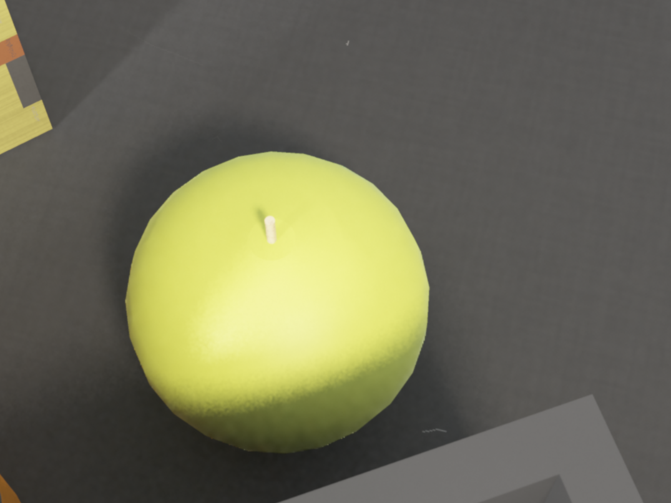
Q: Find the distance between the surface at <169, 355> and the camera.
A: 337 mm
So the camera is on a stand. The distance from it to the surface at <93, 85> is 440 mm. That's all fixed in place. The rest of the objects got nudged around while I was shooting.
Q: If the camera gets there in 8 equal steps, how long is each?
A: 55 mm
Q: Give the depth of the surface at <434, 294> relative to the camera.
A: 405 mm
